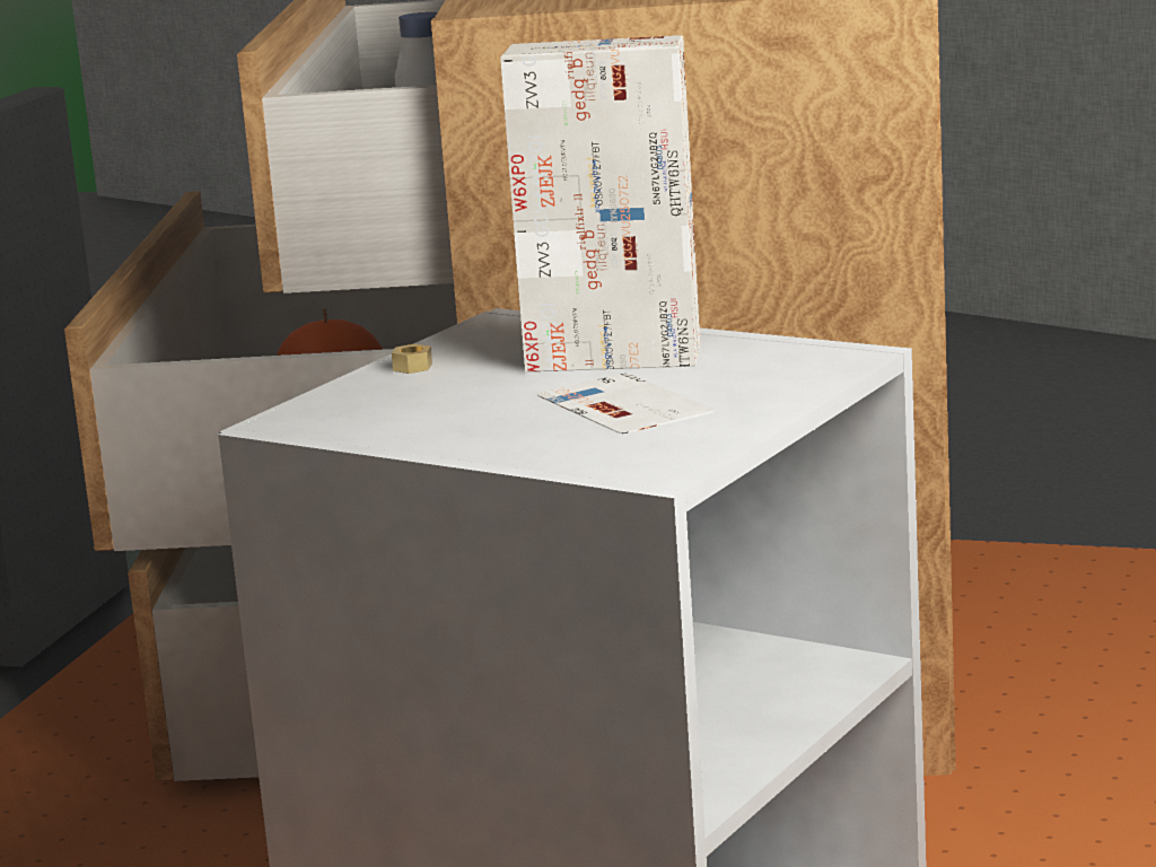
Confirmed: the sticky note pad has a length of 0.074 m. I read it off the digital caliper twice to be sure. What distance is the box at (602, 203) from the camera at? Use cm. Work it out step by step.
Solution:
Physical span ≈ 9.1 cm
Endpoints: (513, 210), (691, 200)
Span in pixels = √((691 − 513)² + (210 − 200)²) = 178 px
Focal length ≈ 2450 px
Distance = focal length × physical span / span in pixels = 2450 × 9.1 / 178 = 125.3 cm
